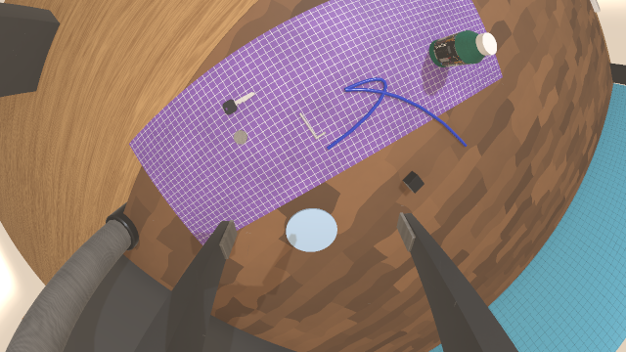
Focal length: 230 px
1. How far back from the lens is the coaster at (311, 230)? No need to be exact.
38 centimeters
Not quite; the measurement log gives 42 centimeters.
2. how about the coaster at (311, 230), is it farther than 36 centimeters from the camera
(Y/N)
Y
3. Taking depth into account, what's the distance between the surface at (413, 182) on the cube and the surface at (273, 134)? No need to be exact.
26 centimeters
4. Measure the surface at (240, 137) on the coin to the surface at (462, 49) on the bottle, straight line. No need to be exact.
38 centimeters
